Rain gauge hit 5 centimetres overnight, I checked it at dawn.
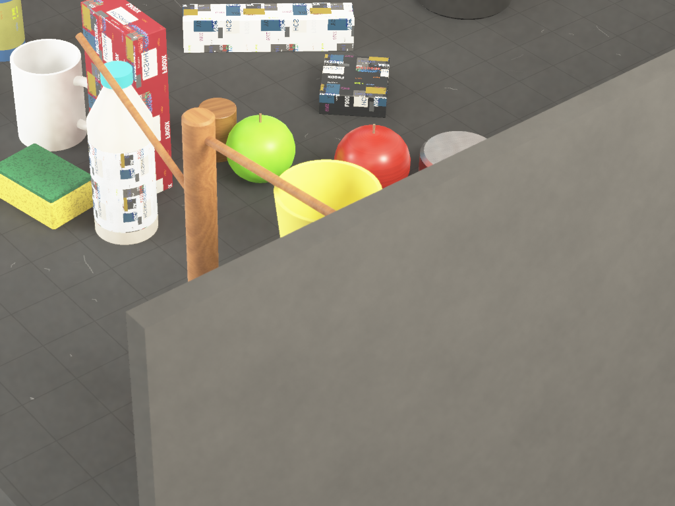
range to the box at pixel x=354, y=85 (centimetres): 178
